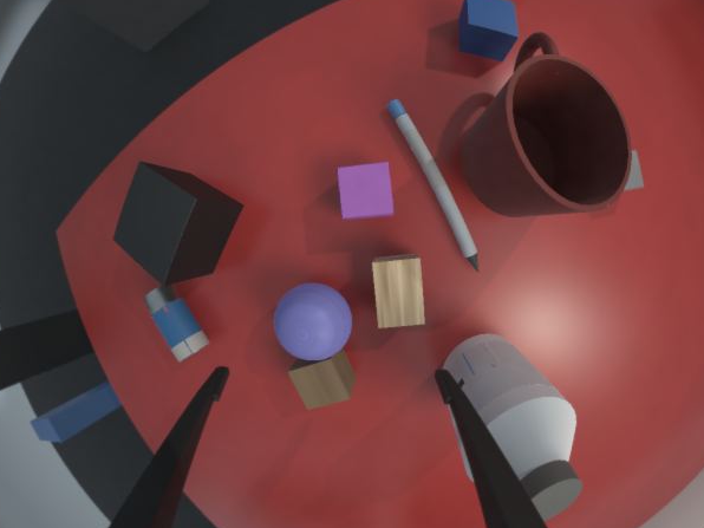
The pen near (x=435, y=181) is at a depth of 7.3 inches.
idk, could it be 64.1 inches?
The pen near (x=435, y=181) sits 7.3 inches from the camera.
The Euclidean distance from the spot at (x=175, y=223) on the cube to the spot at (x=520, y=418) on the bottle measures 8.4 inches.
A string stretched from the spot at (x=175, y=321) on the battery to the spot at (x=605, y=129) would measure 12.6 inches.
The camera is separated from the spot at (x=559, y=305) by 7.6 inches.
